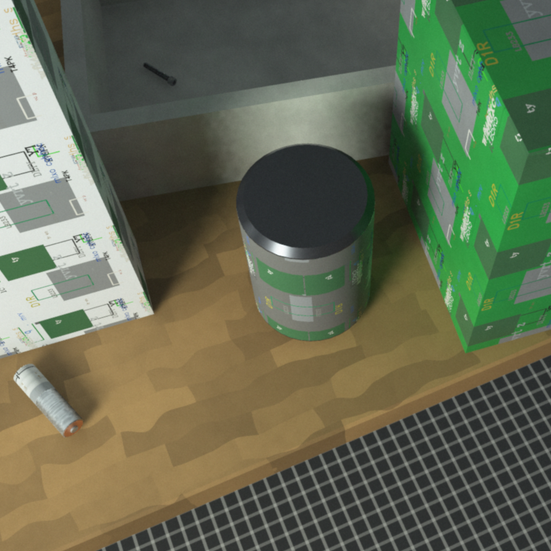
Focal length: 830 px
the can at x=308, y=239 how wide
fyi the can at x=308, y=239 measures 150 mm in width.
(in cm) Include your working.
Real size ≈ 15.0 cm (as stated)
No estimate is needed, so the answer is 15.0 cm.
